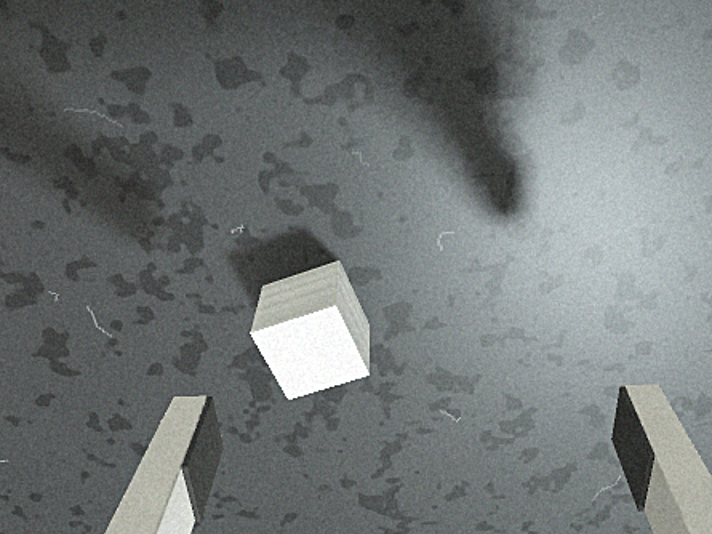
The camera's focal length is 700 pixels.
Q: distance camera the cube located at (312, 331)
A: 6.8 inches
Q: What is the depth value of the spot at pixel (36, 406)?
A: 8.5 inches
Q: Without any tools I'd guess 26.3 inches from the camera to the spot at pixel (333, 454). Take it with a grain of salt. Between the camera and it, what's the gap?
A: 8.8 inches
